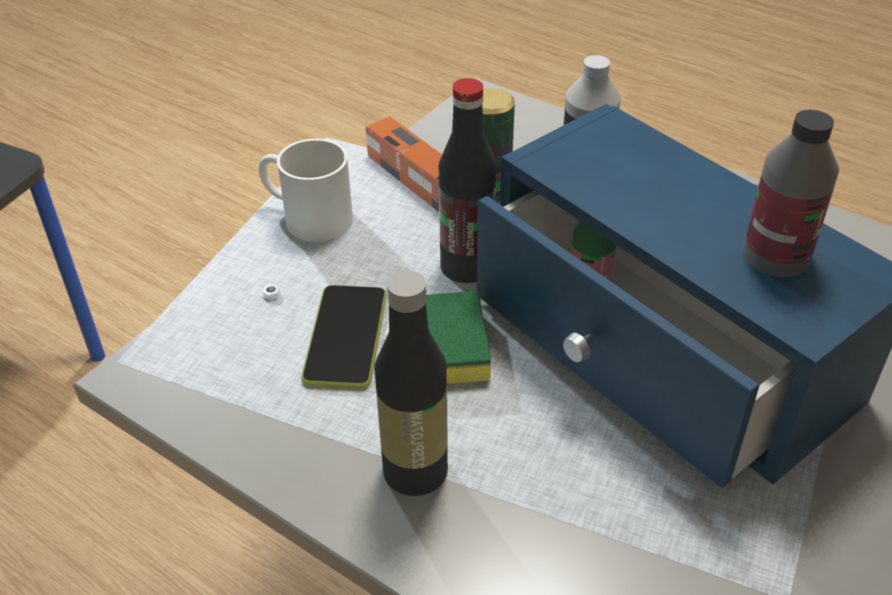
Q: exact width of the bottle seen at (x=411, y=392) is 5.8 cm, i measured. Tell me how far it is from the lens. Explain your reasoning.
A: Physical span = 5.8 cm (from the question)
Edge pixels: (375, 384), (446, 382)
Apparent span = sqrt((446 - 375)**2 + (384 - 382)**2) = 71 px
Focal length ~ 1010 px
Distance from the camera = focal length * physical span / apparent span = 1010 * 5.8 / 71 = 82.5 cm
